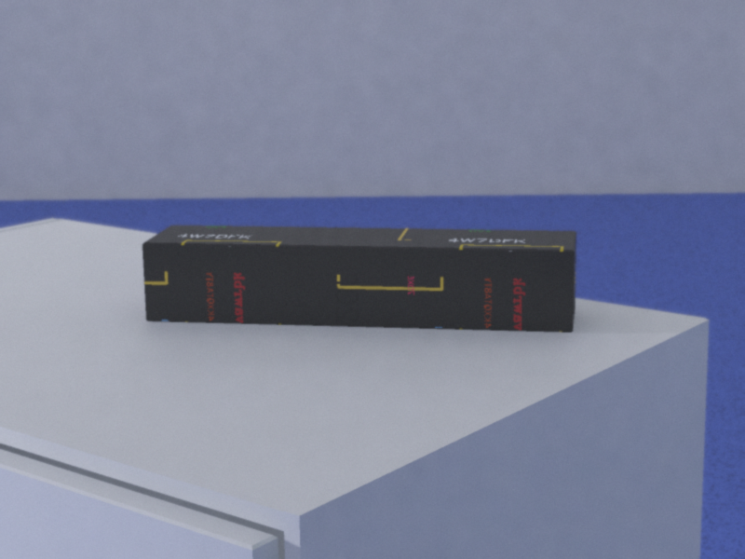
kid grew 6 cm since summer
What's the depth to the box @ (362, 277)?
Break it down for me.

True span: about 20.6 cm
Opposite edges: (143, 275), (575, 281)
Span in the image = sqrt((575 - 143)^2 + (281 - 275)^2) = 432 px
Focal length: about 1420 px
Depth = focal length * true span / span in the image = 1420 * 20.6 / 432 = 67.7 cm
